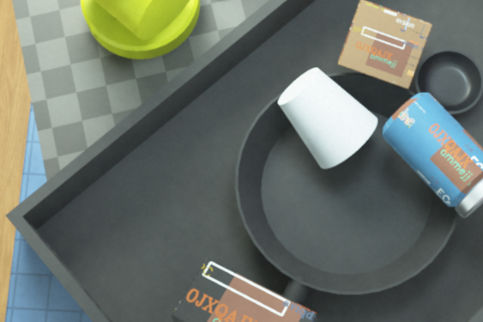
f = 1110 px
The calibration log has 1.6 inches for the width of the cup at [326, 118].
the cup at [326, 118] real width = 1.6 inches
